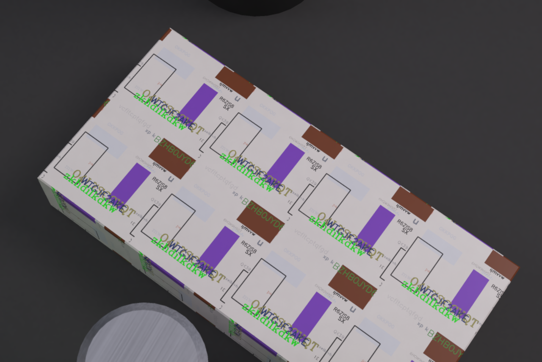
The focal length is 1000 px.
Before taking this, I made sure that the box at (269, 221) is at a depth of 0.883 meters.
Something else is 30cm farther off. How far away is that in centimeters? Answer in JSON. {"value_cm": 118.3}
